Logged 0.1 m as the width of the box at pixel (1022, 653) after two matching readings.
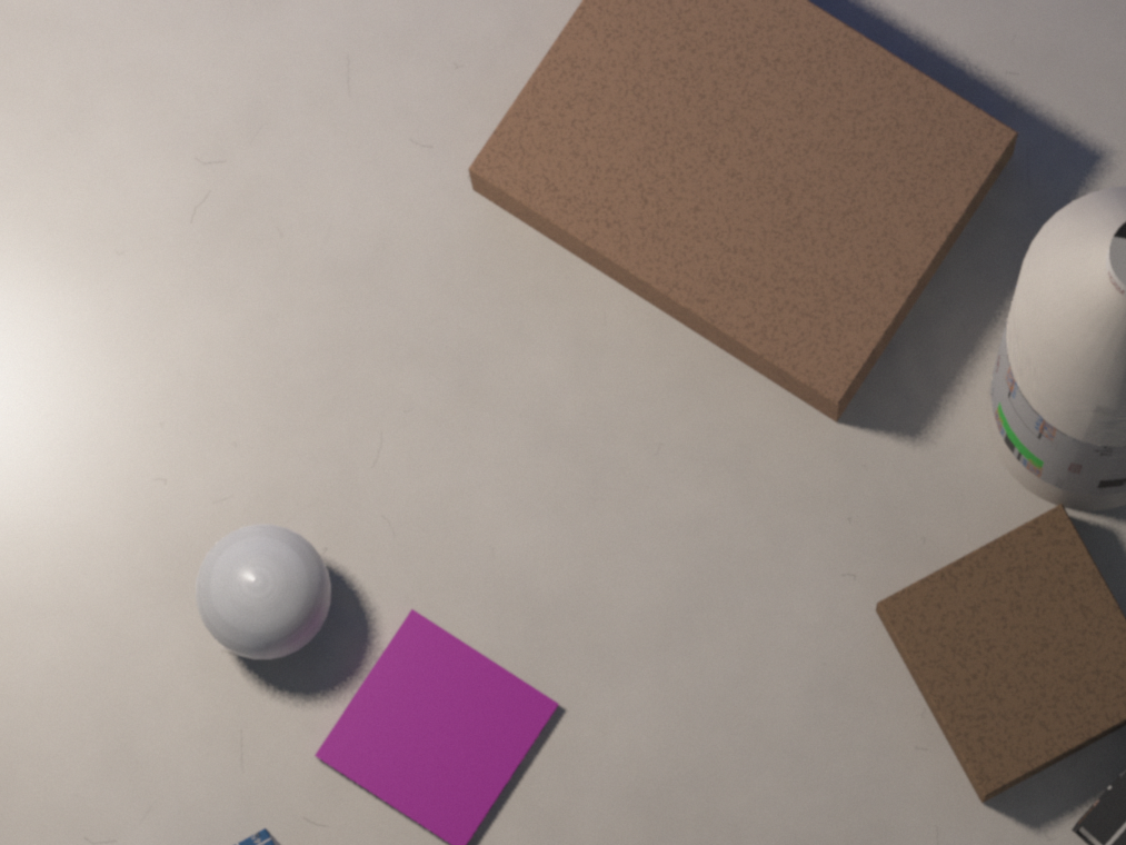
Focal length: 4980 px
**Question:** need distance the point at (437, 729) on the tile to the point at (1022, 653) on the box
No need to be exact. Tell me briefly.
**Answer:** I get 0.3 m.

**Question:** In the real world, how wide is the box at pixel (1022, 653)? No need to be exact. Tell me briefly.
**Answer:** 0.1 m

